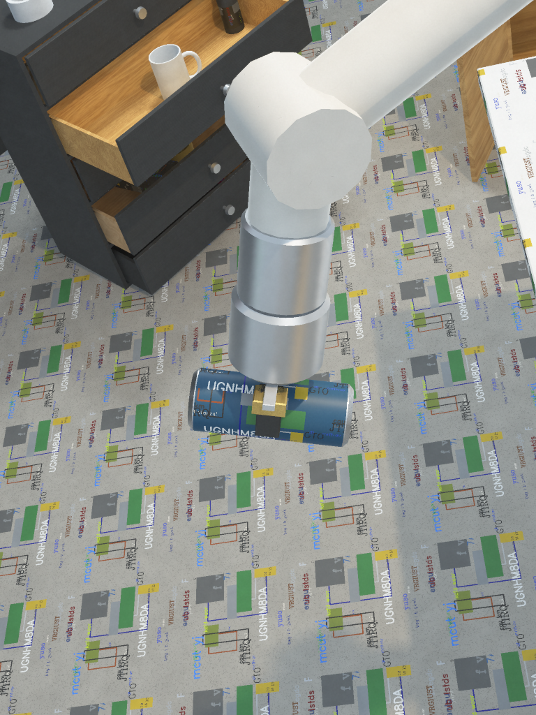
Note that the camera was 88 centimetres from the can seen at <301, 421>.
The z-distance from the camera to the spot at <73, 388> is 261 centimetres.
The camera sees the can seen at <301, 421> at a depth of 88 centimetres.
